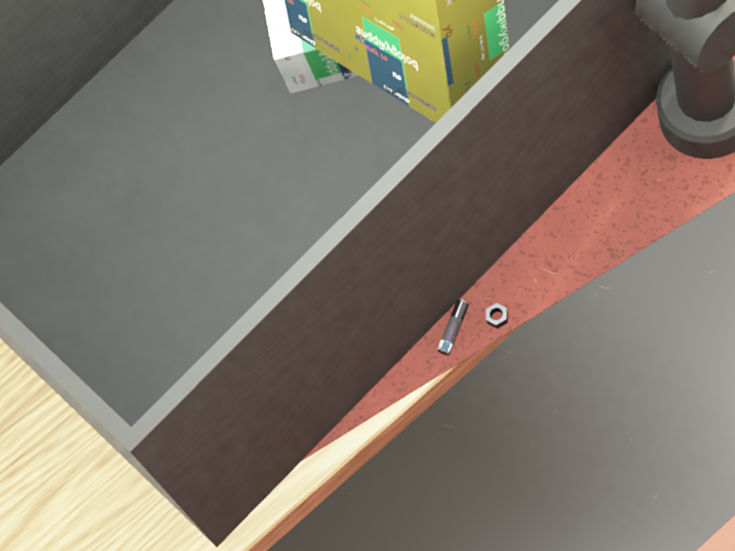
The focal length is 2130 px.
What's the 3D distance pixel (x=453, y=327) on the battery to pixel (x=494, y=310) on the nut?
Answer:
0.04 m.
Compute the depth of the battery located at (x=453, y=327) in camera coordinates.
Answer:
1.66 m.
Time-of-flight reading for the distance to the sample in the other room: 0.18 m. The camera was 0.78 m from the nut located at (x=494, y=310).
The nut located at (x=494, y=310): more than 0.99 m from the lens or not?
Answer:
Nope.
